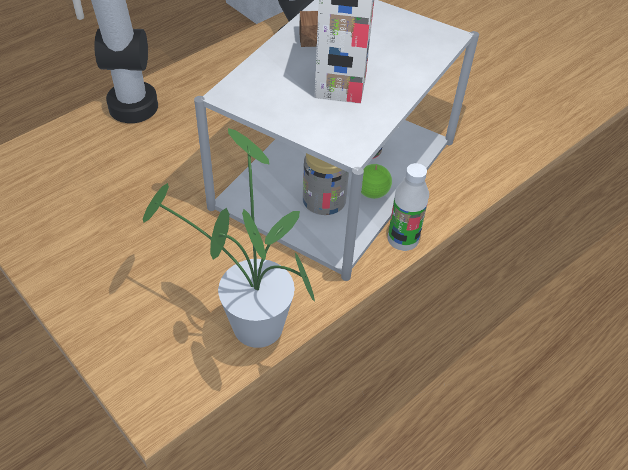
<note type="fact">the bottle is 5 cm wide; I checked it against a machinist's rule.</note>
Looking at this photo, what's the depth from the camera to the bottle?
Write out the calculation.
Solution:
Physical size ≈ 5.0 cm, as given
Edge pixels: (393, 203), (425, 210)
Size in pixels = √((425 − 393)² + (210 − 203)²) = 33 px
Focal length ≈ 720 px
Depth = focal length × physical size ÷ size in pixels = 720 × 5.0 ÷ 33 = 109.1 cm
